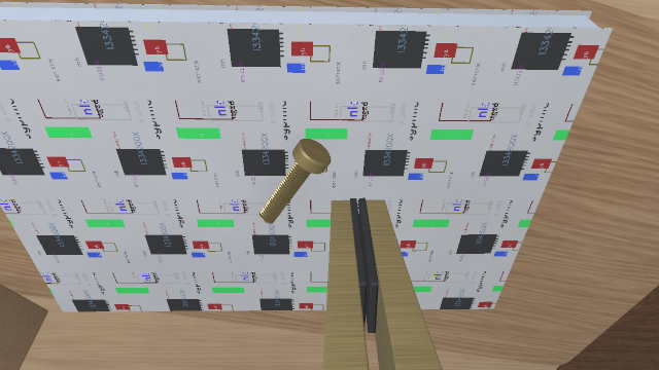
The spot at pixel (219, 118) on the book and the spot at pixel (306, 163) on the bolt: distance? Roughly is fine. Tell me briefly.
Approximately 0.04 meters.
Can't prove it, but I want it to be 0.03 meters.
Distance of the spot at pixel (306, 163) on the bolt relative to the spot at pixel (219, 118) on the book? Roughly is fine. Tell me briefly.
~0.04 meters
